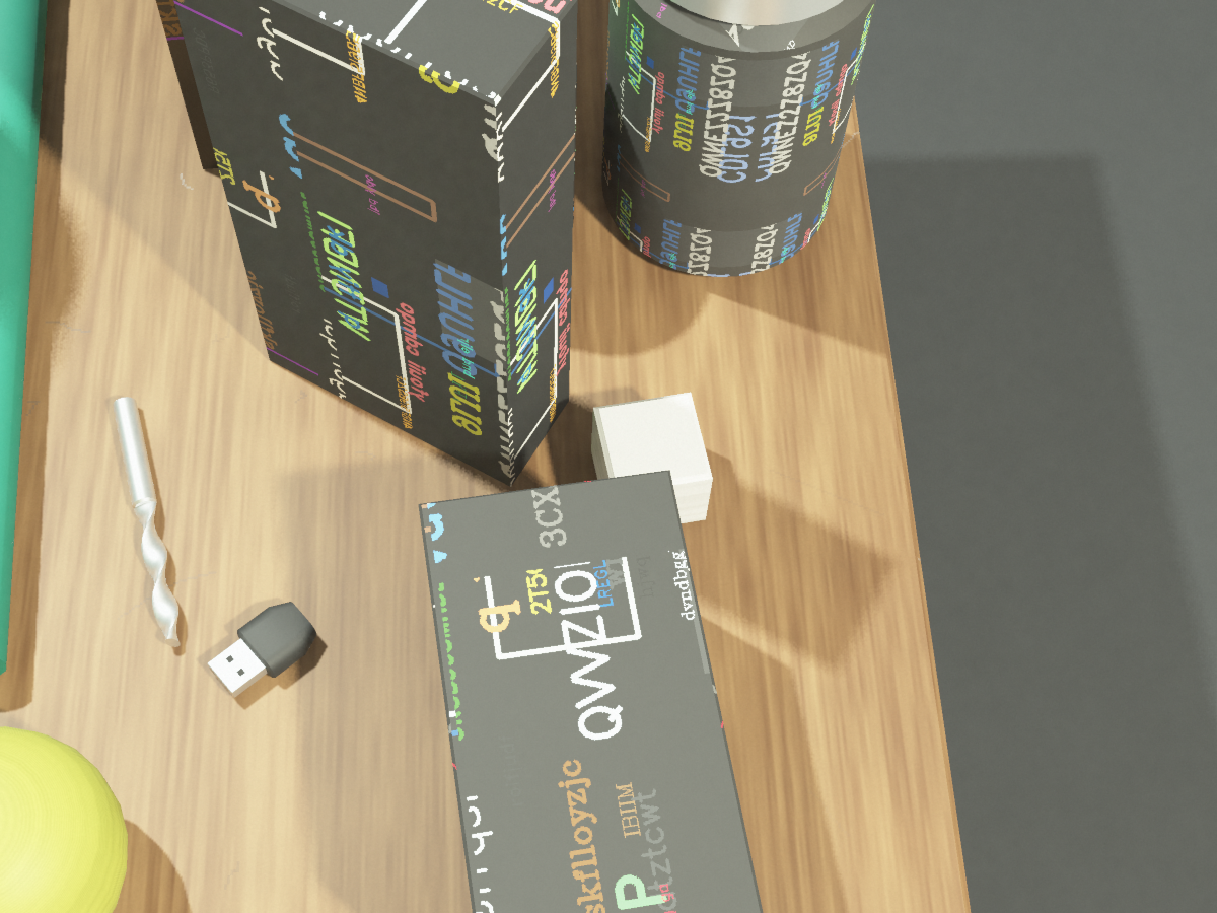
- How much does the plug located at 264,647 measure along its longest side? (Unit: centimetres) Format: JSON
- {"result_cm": 3}
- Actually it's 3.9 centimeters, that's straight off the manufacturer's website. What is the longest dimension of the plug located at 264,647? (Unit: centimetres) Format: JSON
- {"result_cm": 3.9}
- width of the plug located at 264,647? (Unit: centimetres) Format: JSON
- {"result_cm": 2.3}
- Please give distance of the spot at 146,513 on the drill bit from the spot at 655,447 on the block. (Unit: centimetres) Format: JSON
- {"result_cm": 20.1}
